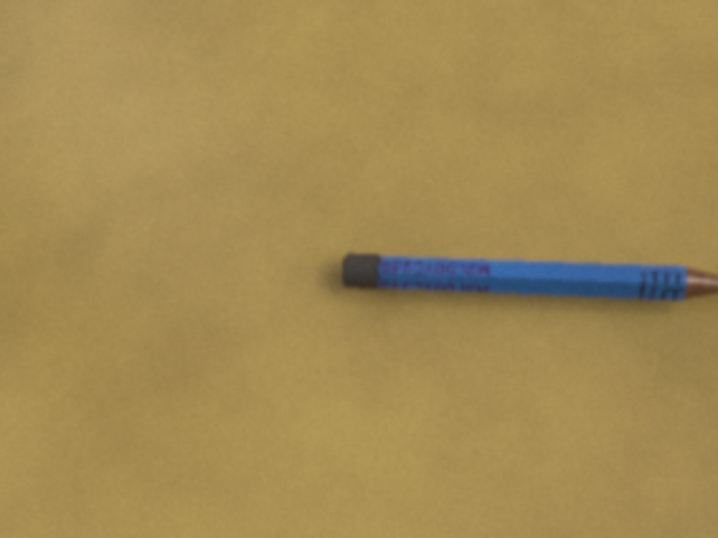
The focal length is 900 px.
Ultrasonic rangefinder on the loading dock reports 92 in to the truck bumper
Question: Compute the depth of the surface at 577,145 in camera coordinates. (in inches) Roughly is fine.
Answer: 12 in

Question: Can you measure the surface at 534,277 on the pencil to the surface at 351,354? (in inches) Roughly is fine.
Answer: 2 in

